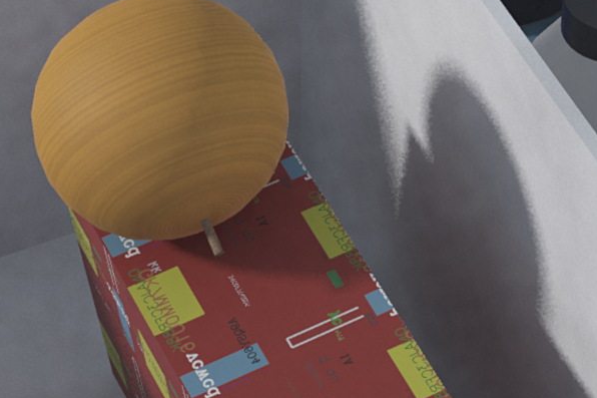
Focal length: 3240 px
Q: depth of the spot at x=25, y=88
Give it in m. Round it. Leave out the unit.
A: 0.97
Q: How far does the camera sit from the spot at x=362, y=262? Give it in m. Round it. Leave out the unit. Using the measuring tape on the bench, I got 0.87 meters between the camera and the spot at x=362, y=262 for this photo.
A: 0.87
